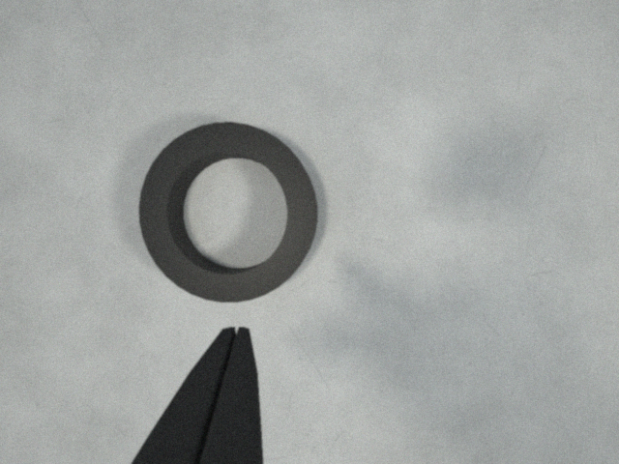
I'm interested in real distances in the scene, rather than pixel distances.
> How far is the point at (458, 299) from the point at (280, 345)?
approximately 5 inches
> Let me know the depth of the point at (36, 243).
approximately 9.3 inches
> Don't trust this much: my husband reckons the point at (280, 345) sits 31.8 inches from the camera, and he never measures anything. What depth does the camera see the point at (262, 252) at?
approximately 9 inches
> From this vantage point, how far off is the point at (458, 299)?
approximately 8.7 inches
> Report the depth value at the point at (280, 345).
approximately 9.1 inches
